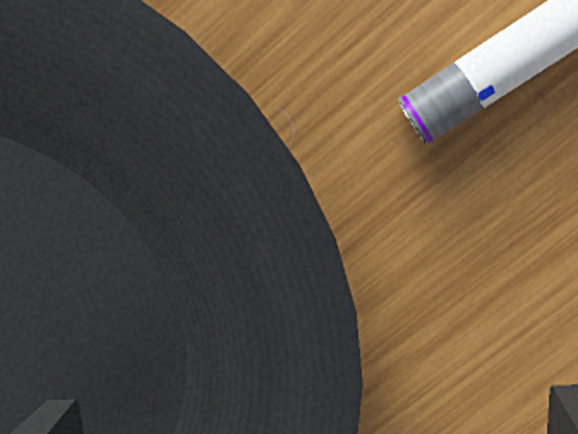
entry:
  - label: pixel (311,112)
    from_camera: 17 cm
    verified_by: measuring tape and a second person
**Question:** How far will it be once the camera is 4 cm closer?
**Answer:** 13 cm

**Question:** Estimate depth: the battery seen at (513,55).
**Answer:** 14.9 cm

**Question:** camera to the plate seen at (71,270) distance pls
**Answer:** 18.1 cm

